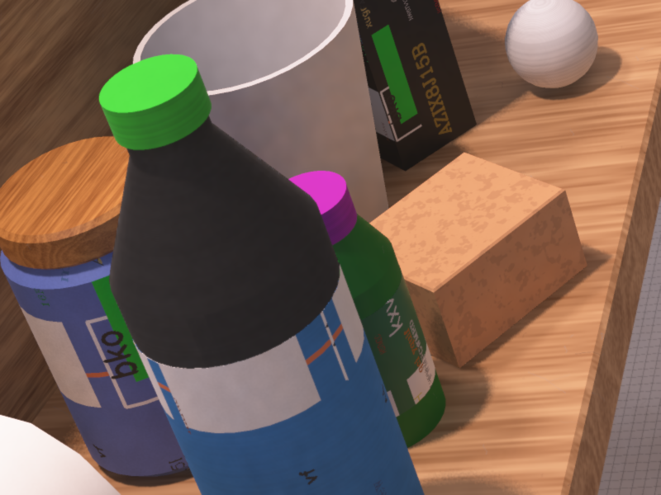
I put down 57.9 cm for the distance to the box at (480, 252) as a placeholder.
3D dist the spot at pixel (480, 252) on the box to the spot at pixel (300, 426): 15.8 cm.
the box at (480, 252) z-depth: 80 cm.
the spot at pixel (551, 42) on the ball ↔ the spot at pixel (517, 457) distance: 22.9 cm.
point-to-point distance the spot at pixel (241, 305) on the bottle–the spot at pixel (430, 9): 30.1 cm.
